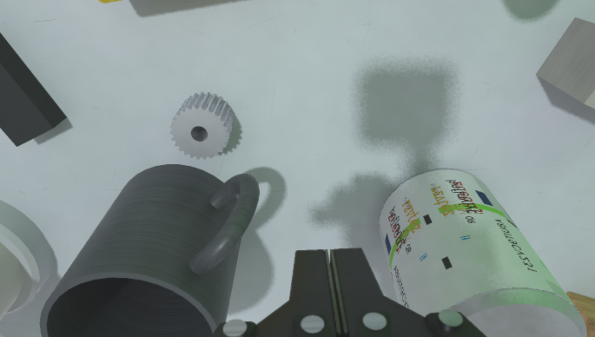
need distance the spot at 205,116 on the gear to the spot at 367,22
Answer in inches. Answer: 3.8
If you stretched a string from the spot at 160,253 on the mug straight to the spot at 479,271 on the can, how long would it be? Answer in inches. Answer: 5.5
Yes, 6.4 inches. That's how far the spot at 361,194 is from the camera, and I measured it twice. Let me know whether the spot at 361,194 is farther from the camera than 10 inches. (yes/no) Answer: No.
